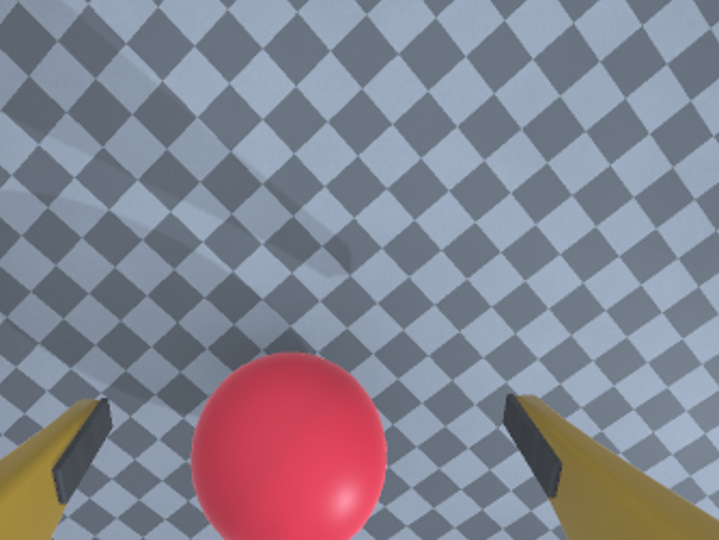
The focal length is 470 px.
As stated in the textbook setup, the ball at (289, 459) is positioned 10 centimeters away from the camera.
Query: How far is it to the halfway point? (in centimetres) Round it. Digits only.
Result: 5
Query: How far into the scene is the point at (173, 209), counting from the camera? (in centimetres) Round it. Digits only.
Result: 12
